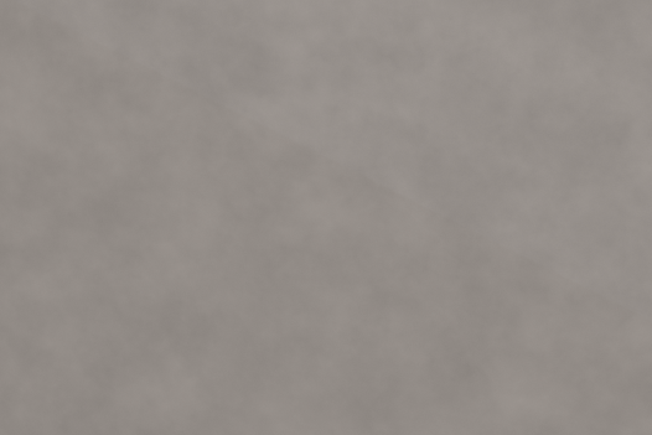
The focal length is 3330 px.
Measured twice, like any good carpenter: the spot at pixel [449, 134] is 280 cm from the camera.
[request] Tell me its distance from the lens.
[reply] 280 cm
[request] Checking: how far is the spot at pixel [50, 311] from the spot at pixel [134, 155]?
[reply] 18 cm
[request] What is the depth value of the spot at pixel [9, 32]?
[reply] 286 cm
